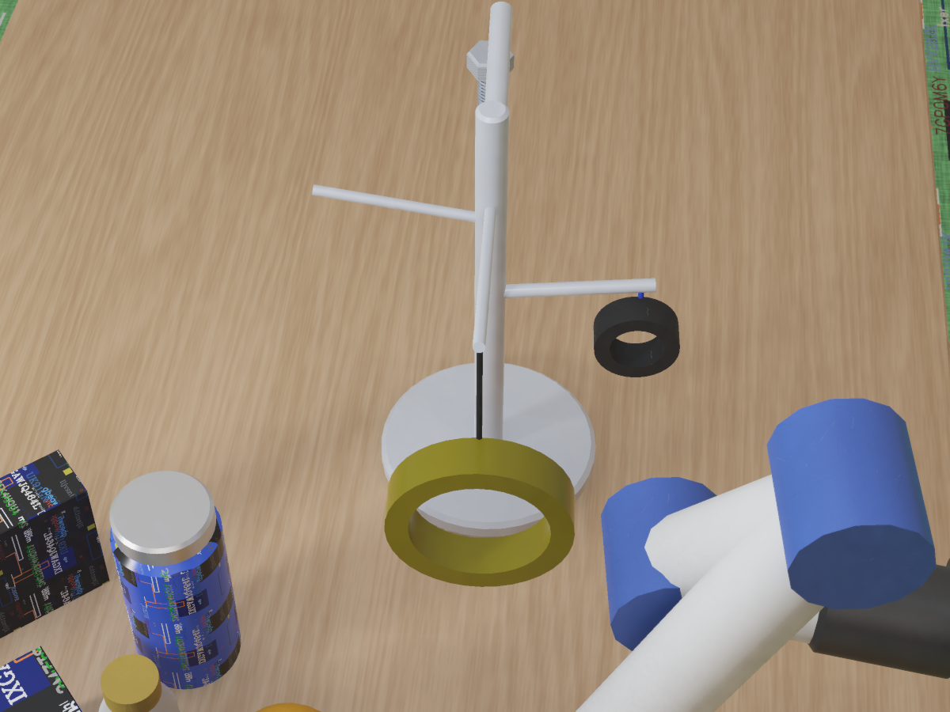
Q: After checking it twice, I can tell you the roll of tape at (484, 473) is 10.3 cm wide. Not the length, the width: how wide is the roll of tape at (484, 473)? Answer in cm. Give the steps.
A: True size: about 10.3 cm (your figure)
No estimate is needed, so the answer is 10.3 cm.
